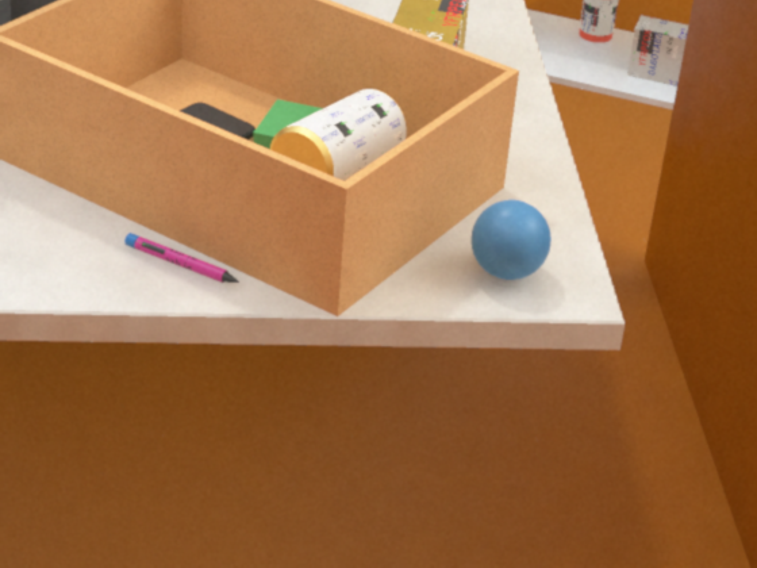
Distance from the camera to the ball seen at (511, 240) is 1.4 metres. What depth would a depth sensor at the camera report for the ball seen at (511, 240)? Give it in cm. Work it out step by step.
Depth = 140.0 cm (as stated)
So the depth is 140.0 cm.
